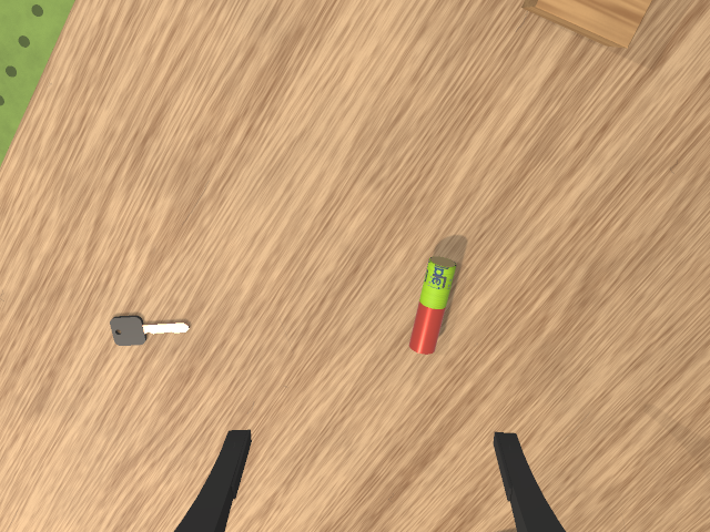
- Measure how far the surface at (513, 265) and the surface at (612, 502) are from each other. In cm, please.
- 23 centimetres
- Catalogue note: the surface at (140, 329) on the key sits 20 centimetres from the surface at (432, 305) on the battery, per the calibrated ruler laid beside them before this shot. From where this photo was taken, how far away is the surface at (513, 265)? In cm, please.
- 40 centimetres
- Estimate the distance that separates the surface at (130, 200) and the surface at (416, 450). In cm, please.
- 27 centimetres
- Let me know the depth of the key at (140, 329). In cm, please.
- 42 centimetres
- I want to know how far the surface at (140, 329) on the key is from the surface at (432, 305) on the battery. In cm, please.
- 20 centimetres
